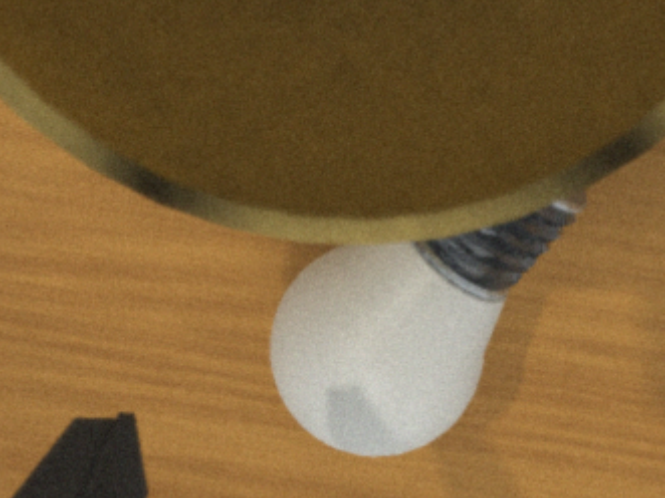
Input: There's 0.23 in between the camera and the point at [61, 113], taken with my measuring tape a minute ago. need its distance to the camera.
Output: Roughly 3.5 in. The 0.23 in figure must have the wrong number or unit.
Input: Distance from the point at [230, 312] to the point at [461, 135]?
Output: Approximately 5.2 in.
